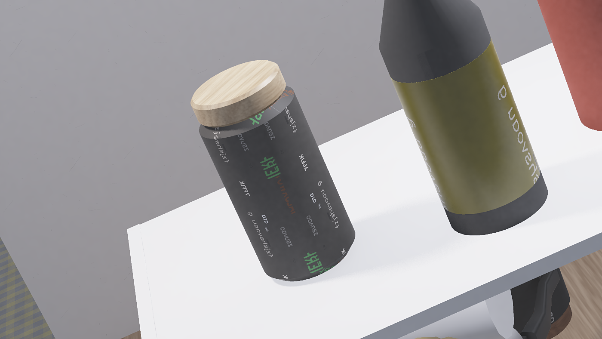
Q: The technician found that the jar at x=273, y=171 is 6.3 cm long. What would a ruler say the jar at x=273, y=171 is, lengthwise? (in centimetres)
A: 6.3
